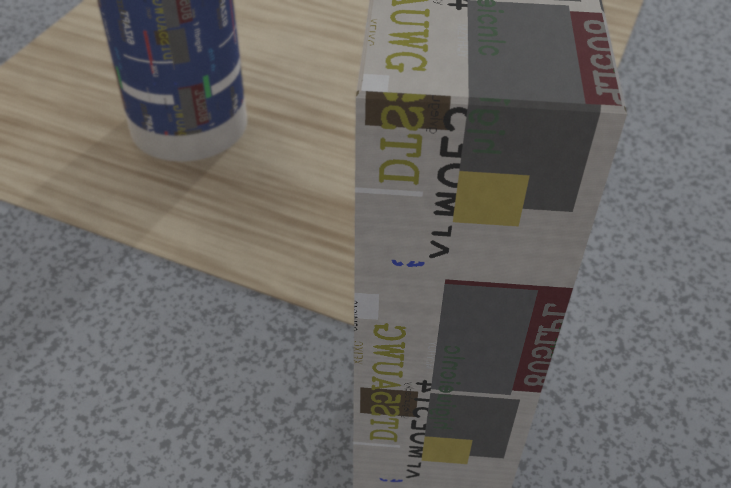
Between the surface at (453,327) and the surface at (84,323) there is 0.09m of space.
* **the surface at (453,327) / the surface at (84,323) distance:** 0.09m
